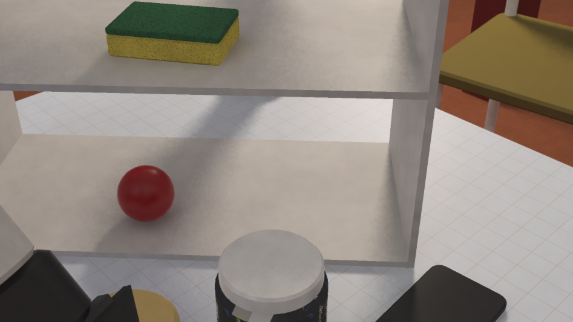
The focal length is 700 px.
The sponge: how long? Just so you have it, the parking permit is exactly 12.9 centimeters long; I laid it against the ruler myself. Approx. 11.6 centimeters
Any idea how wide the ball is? Approx. 5.5 centimeters
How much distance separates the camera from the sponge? Approx. 59.4 centimeters
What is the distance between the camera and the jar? Approx. 46.8 centimeters
